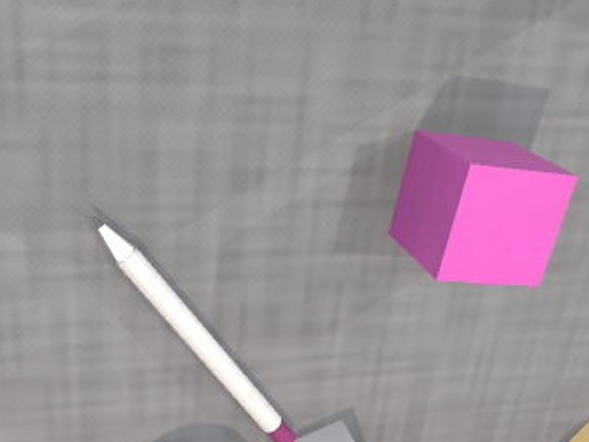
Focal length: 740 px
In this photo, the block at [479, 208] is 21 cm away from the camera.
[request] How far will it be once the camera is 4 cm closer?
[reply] 17 cm.
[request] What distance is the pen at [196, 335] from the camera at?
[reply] 23 cm.
